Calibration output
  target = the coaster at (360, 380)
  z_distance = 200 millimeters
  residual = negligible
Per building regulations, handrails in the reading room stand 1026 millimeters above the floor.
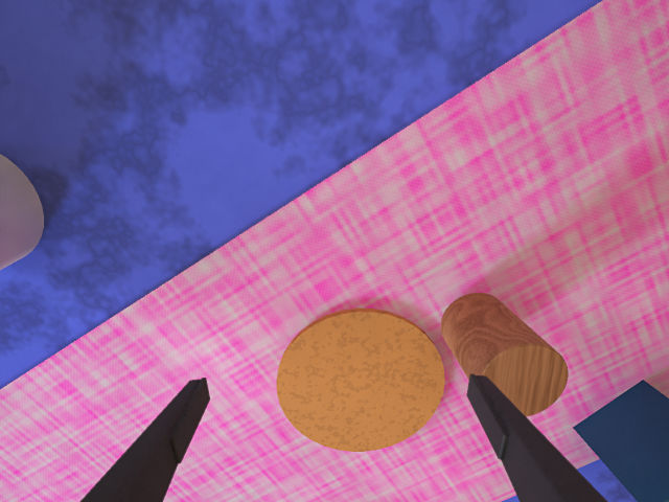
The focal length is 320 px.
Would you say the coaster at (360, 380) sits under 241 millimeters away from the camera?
Yes
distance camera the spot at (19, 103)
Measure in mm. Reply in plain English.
It's 157 millimeters away.
